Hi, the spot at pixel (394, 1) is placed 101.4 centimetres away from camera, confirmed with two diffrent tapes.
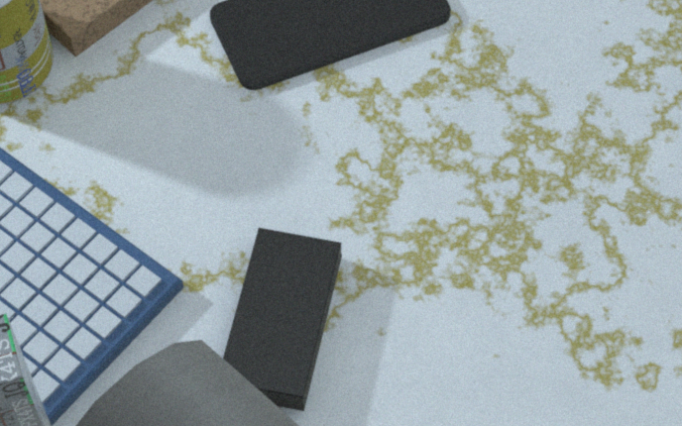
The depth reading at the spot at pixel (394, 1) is 101.4 centimetres.
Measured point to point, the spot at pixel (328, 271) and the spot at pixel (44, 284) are 14.8 centimetres apart.
